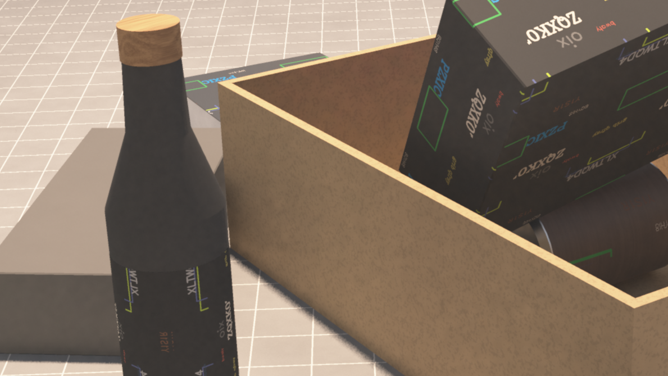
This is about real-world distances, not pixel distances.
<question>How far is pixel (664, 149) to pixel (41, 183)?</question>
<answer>49.5 cm.</answer>
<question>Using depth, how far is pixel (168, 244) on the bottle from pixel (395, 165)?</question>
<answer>37.4 cm.</answer>
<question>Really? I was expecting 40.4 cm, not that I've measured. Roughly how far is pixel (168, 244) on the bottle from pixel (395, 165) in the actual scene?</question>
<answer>37.4 cm.</answer>
